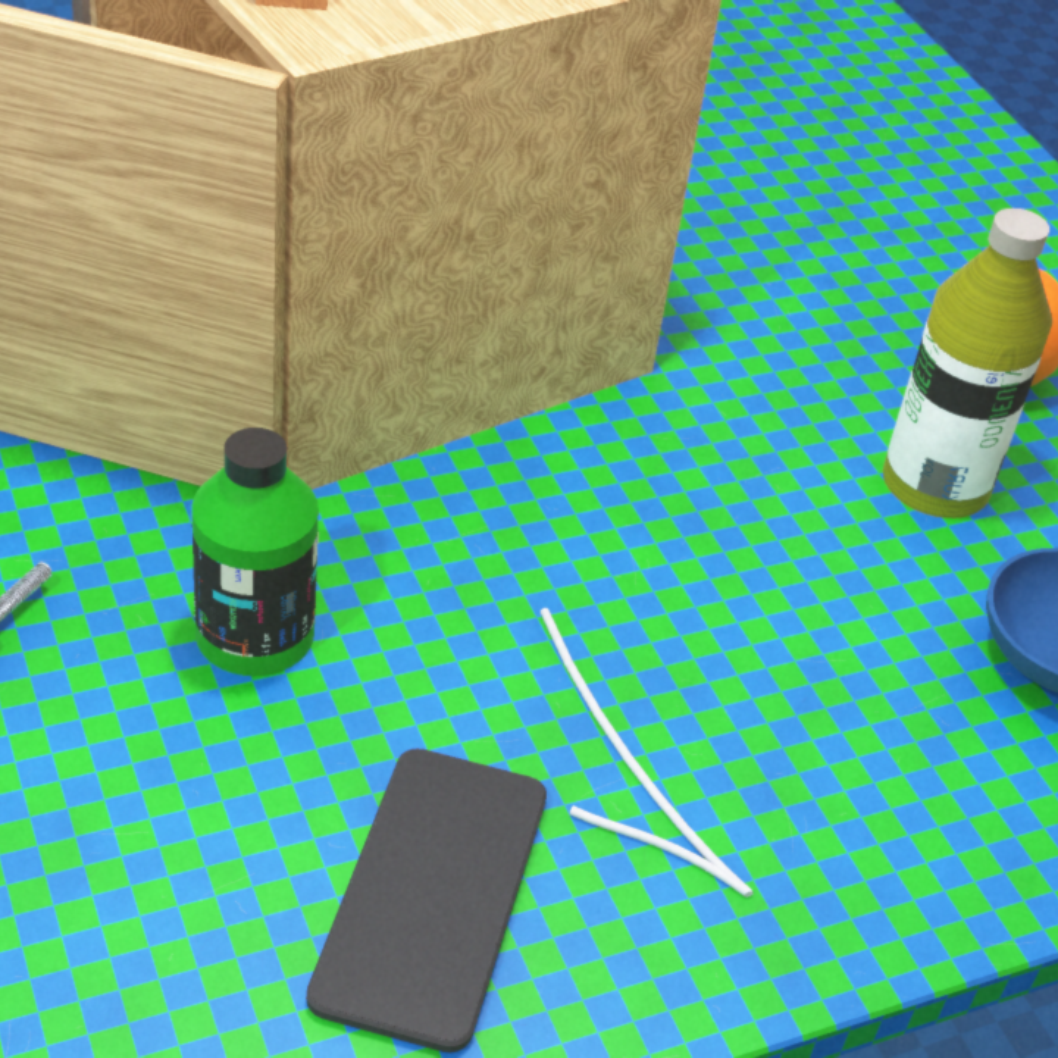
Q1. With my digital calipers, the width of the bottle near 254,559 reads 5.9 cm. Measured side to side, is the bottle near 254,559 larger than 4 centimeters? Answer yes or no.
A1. yes

